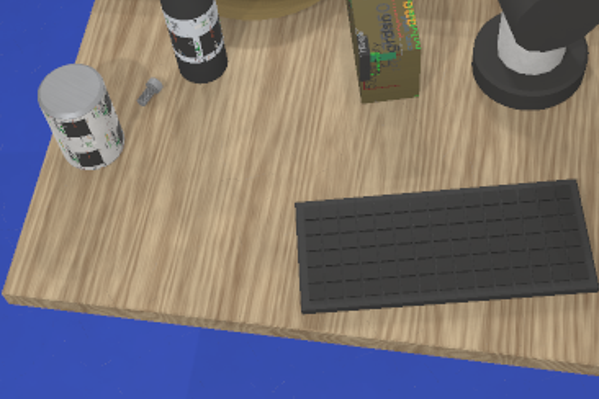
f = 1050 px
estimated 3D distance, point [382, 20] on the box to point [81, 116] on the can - 13.6 inches
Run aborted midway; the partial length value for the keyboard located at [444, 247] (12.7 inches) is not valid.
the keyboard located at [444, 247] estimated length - 11.8 inches
